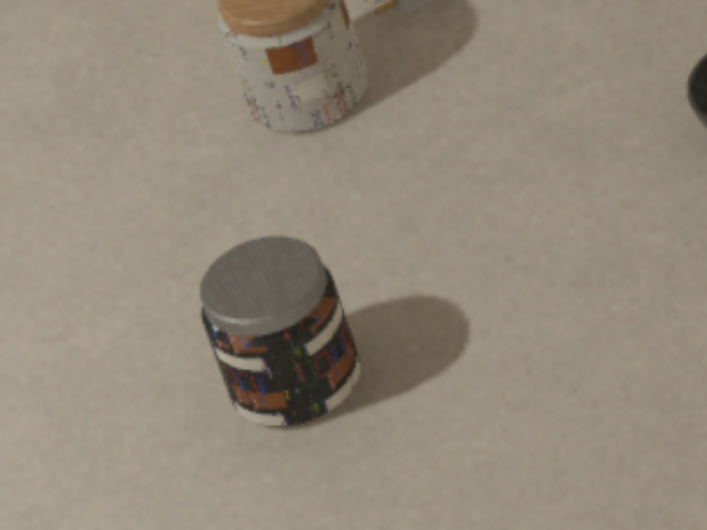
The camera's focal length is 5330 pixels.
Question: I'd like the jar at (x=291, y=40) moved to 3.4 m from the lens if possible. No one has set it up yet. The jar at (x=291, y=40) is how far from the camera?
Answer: 3.63 m

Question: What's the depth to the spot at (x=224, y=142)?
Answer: 3.7 m

